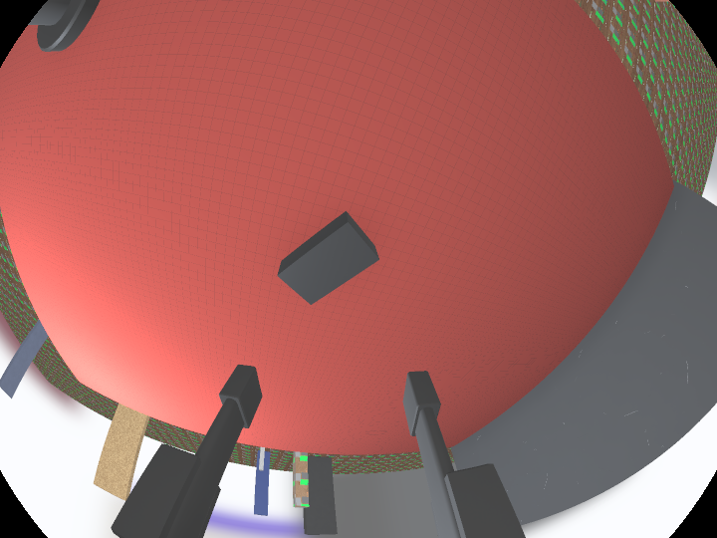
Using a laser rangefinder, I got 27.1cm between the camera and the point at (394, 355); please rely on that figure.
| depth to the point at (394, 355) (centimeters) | 27.1 |
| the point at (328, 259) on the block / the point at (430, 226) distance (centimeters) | 8.1 |
